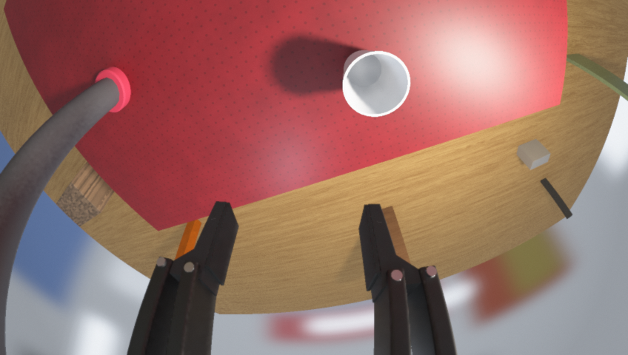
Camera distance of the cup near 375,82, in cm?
33 centimeters.
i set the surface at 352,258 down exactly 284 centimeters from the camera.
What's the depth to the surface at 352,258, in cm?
284 centimeters.
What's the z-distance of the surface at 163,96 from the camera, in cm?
34 centimeters.
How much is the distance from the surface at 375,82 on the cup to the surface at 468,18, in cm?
22 centimeters.
